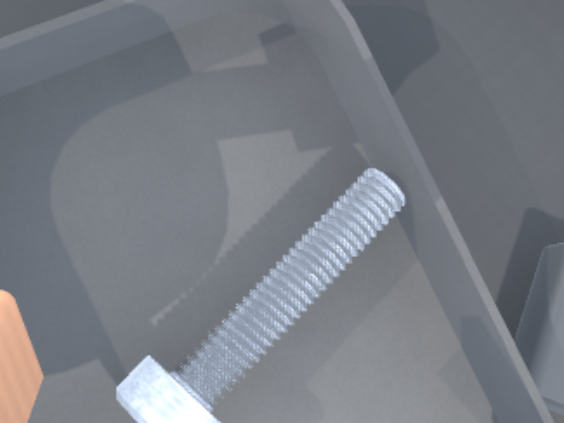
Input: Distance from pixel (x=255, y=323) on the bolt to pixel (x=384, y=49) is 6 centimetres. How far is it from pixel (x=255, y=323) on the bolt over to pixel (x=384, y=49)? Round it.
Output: Straight line: 6 centimetres.
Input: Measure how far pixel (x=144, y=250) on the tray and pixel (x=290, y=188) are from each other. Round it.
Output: 3 centimetres
